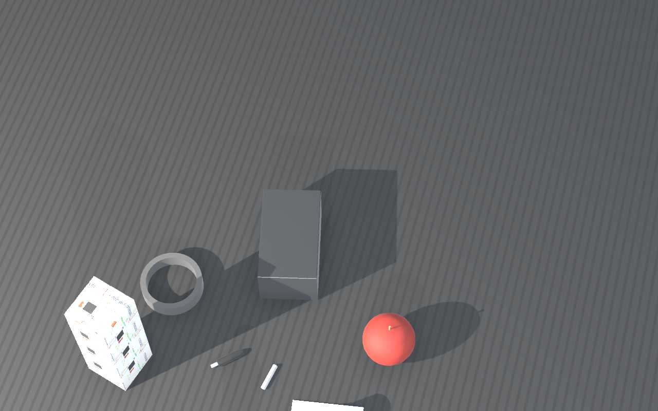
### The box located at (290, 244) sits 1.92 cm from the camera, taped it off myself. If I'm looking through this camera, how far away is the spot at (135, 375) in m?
1.9 metres

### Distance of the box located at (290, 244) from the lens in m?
About 1.92 metres, going by the photo. Is 1.92 cm a typo?

